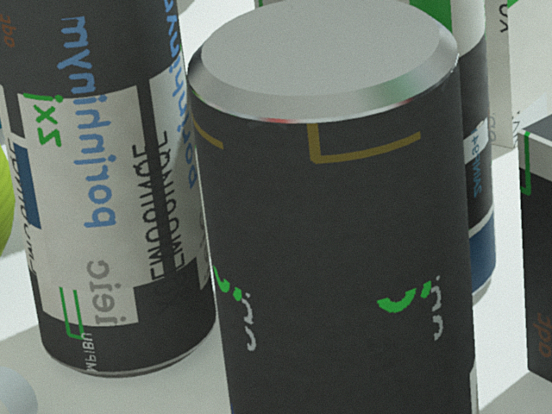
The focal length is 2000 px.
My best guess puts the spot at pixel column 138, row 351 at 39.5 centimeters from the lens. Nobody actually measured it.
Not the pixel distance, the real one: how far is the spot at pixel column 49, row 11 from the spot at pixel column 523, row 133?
Around 12.9 centimeters.
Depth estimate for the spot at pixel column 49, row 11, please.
Around 52.4 centimeters.
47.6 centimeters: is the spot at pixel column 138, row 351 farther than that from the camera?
Yes.
